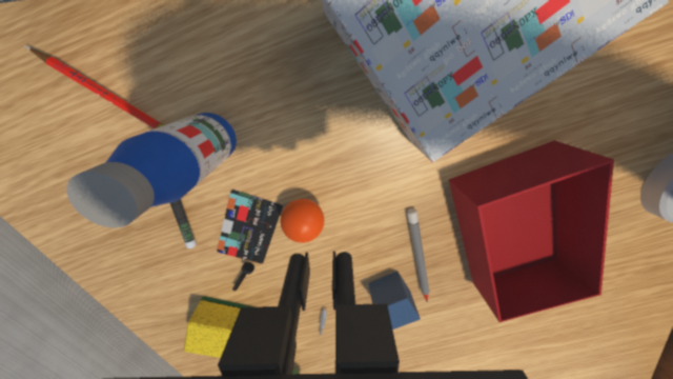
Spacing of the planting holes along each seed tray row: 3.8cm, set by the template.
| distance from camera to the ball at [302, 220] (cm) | 21.9 |
